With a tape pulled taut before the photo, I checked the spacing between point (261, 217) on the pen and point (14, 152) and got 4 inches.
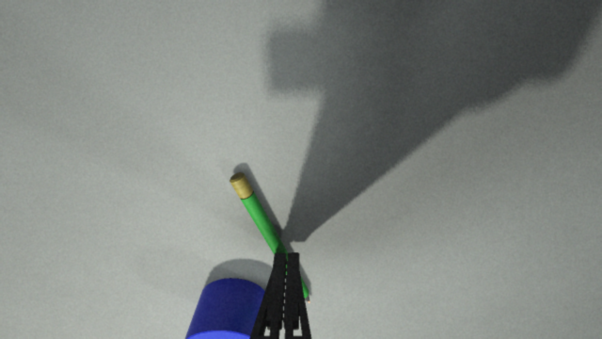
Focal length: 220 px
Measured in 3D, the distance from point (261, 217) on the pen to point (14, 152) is 4 inches.
